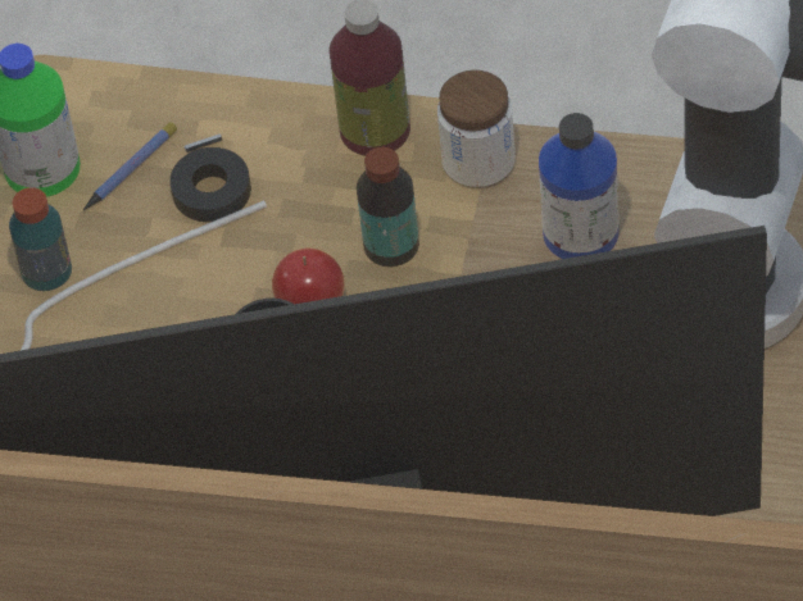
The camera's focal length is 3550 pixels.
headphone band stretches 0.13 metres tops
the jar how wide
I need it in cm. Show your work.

Depth: about 316.3 cm
Edge pixels: (439, 131), (511, 124)
Size in the image = sqrt((511 - 439)^2 + (131 - 124)^2) = 72 px
Real size = depth * size in the image / focal length = 316.3 * 72 / 3550 = 6.4 cm
